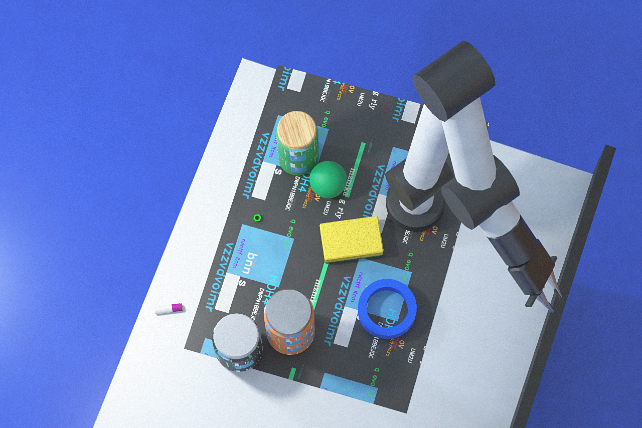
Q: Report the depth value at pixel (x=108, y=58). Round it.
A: ~4 metres
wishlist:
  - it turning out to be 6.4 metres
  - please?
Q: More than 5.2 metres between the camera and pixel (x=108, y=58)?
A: no
